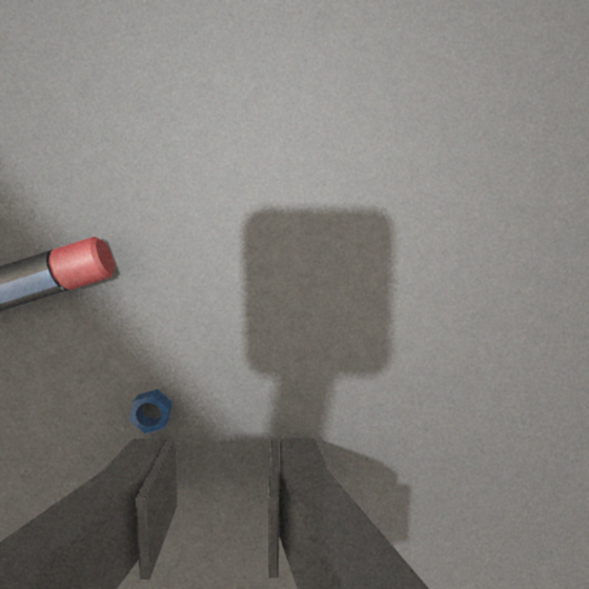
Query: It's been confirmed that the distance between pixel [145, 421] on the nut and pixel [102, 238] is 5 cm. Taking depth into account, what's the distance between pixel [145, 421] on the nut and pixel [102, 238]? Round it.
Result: 5 cm
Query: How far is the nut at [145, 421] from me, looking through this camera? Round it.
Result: Around 12 cm
